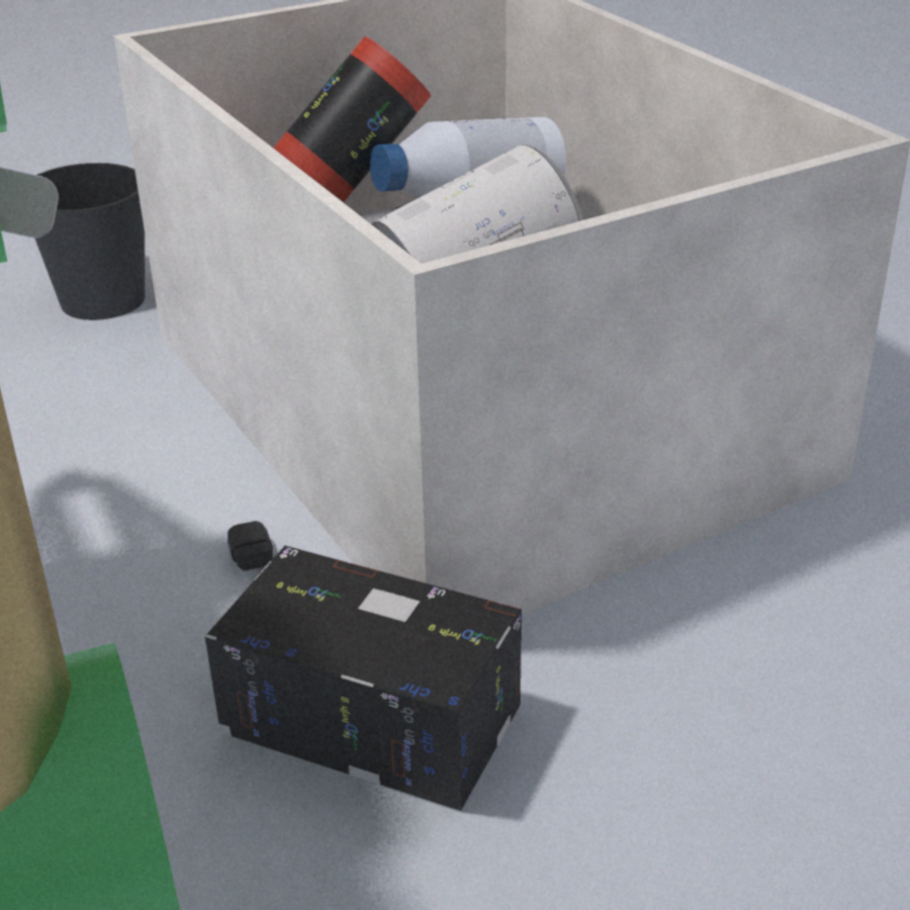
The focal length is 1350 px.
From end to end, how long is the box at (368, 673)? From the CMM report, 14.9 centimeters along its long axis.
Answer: 14.9 centimeters
